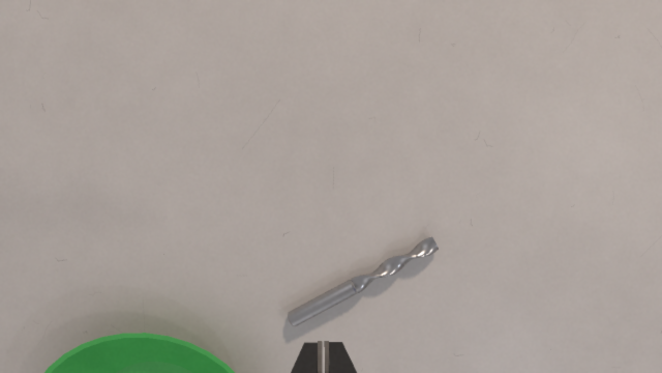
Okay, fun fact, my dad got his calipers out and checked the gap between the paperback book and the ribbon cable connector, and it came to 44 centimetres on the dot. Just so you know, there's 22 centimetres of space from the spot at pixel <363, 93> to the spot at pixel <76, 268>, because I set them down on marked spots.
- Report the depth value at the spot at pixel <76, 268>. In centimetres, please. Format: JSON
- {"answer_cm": 27.6}
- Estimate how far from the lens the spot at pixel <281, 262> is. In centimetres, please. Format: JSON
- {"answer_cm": 28}
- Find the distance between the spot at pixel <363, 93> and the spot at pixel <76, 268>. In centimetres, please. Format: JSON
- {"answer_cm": 22}
